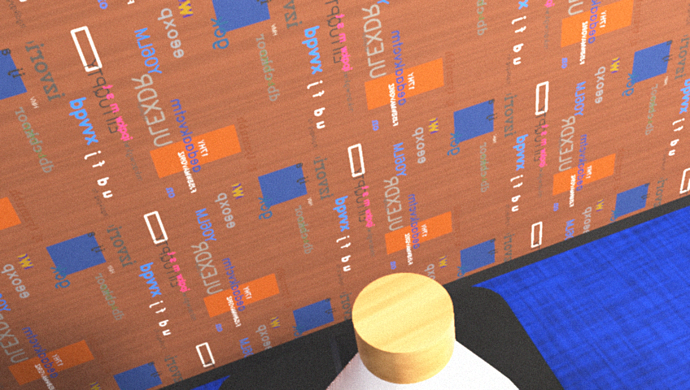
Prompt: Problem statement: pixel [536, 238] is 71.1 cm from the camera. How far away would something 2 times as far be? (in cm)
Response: 142.2

